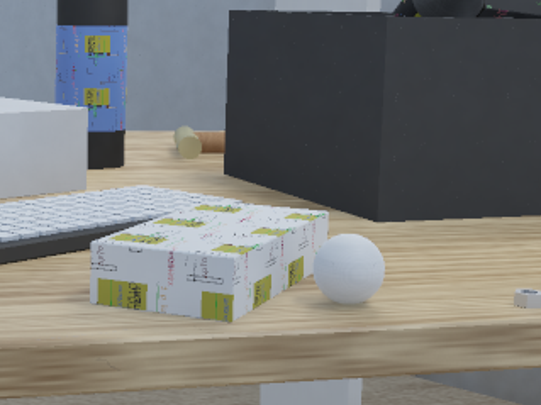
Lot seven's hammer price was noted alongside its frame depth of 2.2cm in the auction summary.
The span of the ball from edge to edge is 4.2cm.
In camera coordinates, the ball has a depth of 78cm.
